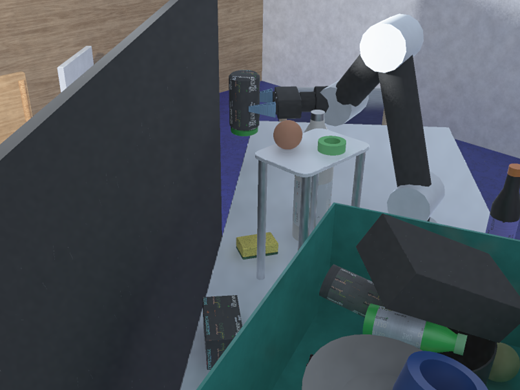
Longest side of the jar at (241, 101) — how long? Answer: roughly 164 millimeters
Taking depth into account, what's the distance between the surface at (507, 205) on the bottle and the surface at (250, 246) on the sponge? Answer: roughly 554 millimeters
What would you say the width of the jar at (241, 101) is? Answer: roughly 75 millimeters
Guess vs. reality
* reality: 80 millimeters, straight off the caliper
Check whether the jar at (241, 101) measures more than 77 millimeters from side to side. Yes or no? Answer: yes
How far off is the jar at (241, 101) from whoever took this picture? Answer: roughly 1638 millimeters
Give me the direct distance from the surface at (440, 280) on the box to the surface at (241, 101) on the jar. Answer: roughly 892 millimeters
